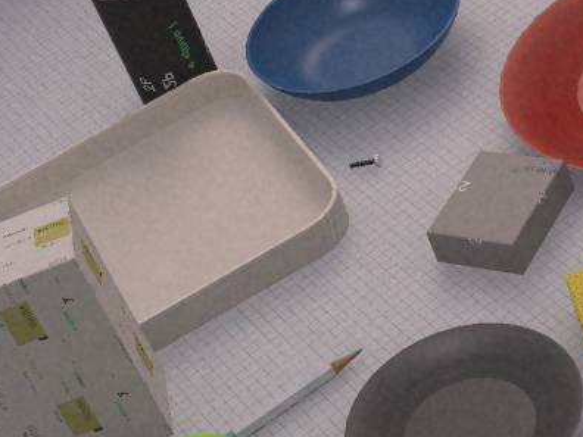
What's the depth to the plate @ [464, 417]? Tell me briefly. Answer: Depth: 1.137 meters.
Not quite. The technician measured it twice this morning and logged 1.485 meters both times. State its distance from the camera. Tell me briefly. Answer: Depth: 1.485 meters.
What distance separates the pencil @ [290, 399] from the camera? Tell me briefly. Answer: The camera is 1.558 meters from the pencil @ [290, 399].
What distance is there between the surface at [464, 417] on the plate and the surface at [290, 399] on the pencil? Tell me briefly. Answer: It comes to 0.156 meters.
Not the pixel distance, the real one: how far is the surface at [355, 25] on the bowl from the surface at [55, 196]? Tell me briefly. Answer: Straight line: 0.355 meters.
